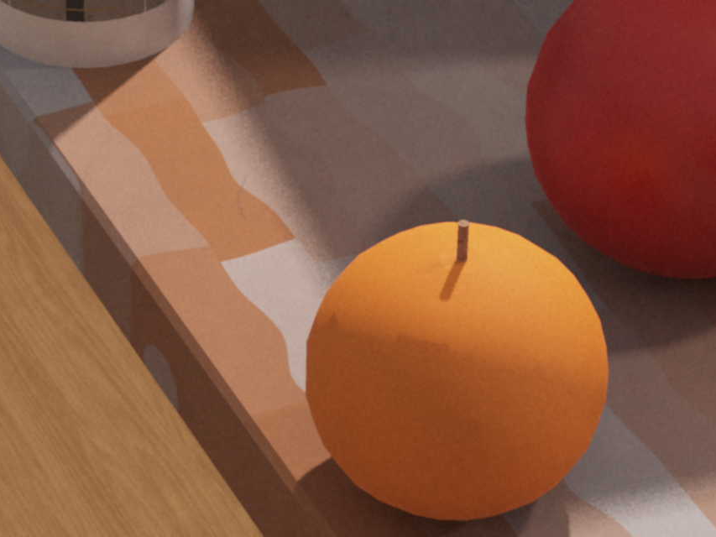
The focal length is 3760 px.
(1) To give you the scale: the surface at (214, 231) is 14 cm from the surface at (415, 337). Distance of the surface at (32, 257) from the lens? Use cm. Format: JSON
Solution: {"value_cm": 236.9}
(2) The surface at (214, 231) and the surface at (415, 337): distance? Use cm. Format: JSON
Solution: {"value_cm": 14}
